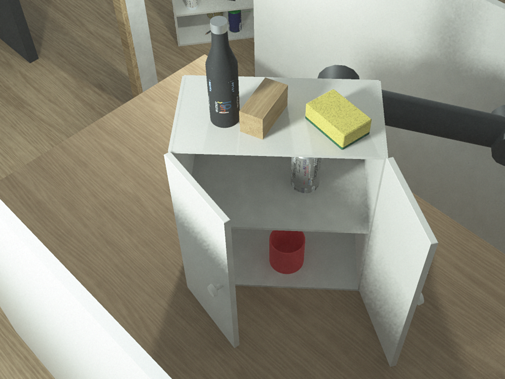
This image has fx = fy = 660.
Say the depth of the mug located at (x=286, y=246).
1.691 m.
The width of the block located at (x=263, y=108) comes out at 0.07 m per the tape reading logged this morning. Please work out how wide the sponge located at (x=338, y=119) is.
0.08 m.
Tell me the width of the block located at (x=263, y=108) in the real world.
0.07 m.
